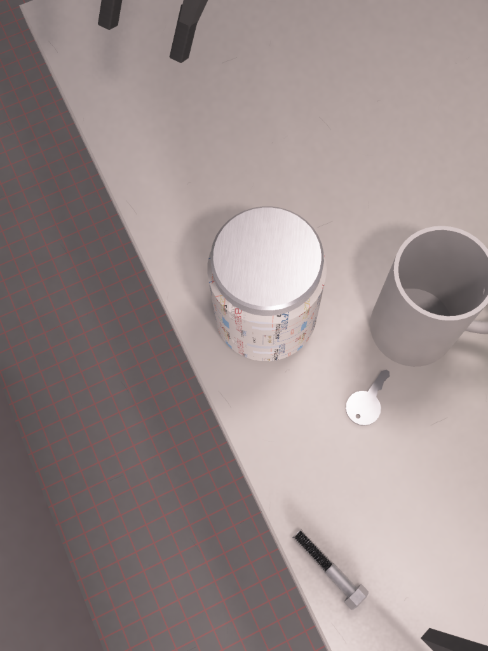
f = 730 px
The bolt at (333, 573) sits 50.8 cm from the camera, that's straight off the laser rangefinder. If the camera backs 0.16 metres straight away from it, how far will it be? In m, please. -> 0.668 metres
